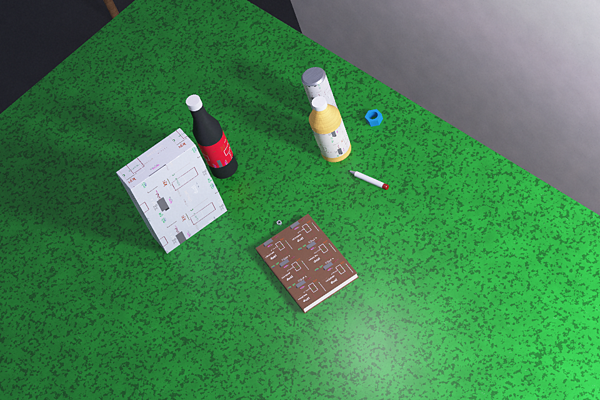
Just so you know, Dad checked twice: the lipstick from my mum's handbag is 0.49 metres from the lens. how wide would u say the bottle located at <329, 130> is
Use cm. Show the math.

Depth ≈ 289.4 cm
Edges: (314, 134), (343, 123)
Apparent span = √((343 − 314)² + (134 − 123)²) = 31 px
Focal length ≈ 1390 px
Real span = depth × apparent span / focal length = 289.4 × 31 / 1390 = 6.5 cm
